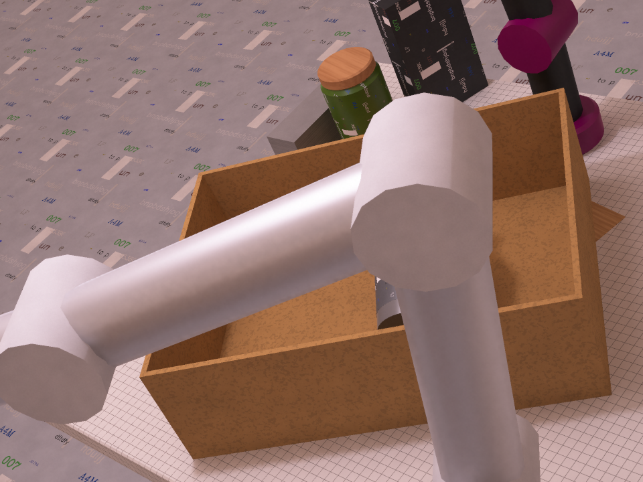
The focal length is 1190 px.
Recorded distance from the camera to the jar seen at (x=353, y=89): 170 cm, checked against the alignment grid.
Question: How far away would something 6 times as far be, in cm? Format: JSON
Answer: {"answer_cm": 1020}

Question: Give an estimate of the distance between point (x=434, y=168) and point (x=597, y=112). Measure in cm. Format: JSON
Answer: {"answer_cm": 85}

